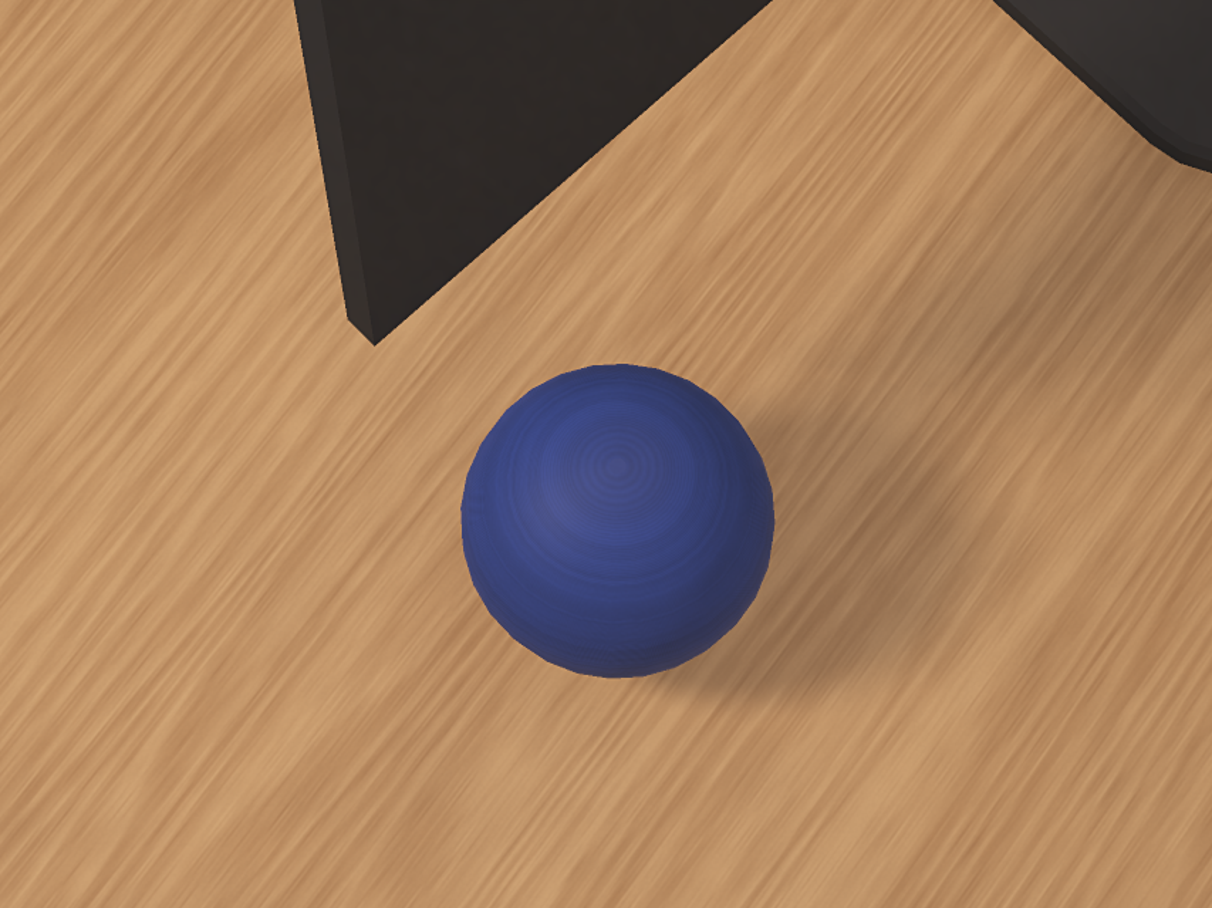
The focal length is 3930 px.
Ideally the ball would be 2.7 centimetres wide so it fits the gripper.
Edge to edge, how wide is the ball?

around 6.5 centimetres

